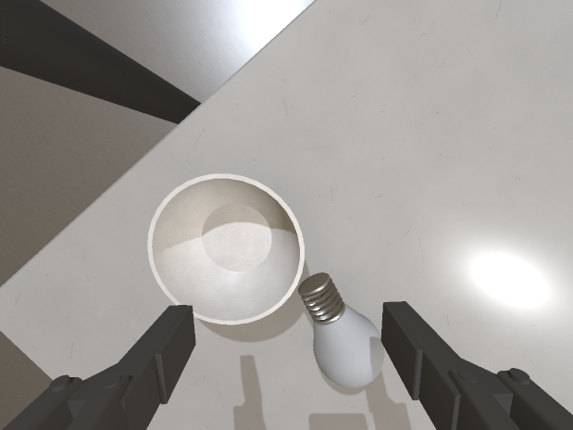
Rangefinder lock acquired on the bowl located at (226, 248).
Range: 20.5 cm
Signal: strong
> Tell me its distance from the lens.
20.5 cm.
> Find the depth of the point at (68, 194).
102.1 cm.
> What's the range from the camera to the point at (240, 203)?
19.7 cm.
